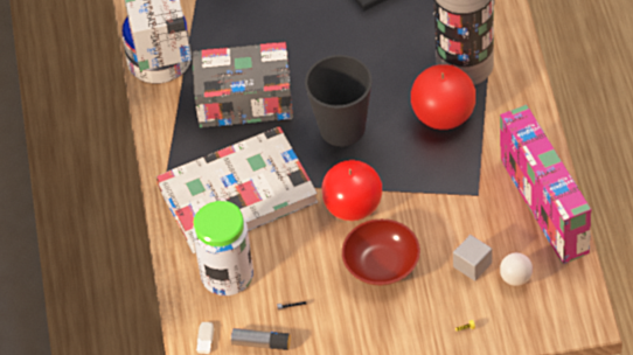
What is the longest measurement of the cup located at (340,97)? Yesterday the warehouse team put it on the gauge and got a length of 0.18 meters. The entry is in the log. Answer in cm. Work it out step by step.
Physical span ≈ 18.0 cm (from the question)
So the length is 18.0 cm.
